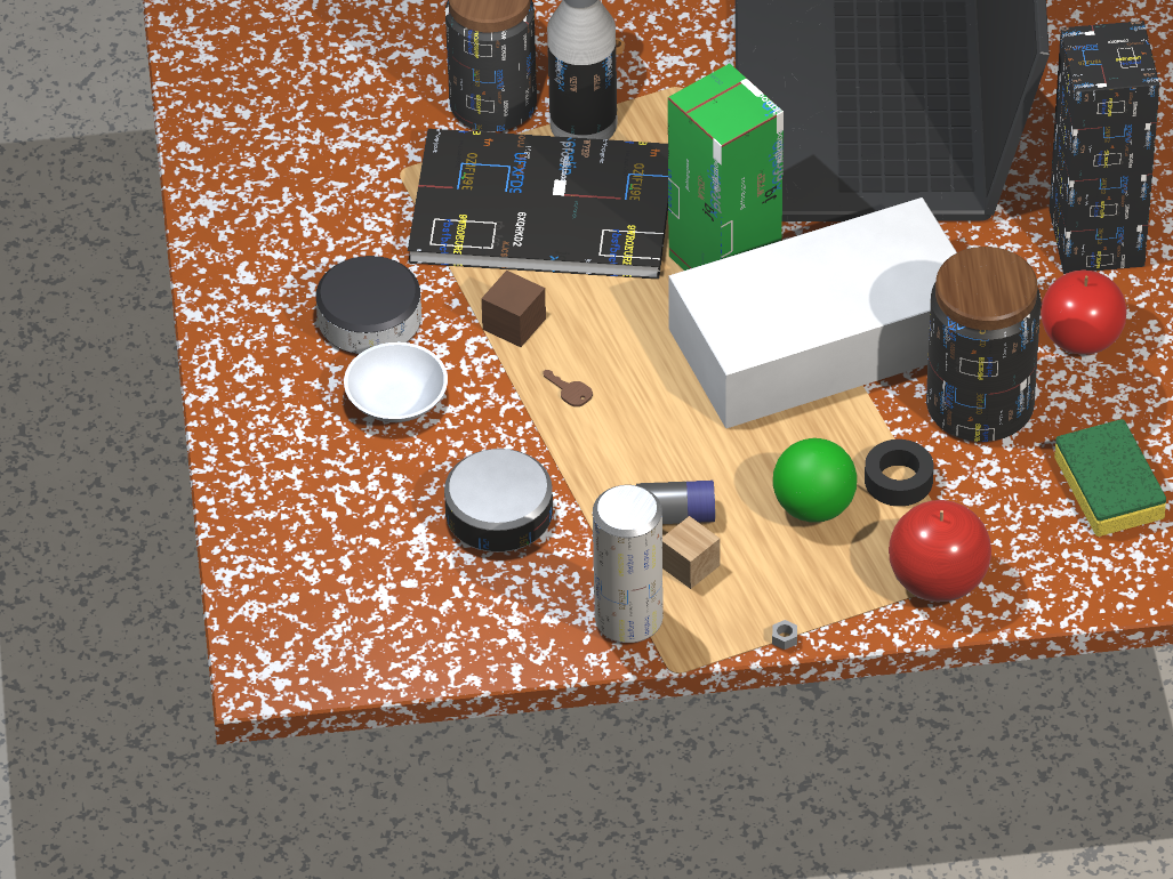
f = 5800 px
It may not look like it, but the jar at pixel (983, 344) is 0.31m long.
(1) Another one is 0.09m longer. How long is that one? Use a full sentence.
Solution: It works out to 0.4m.
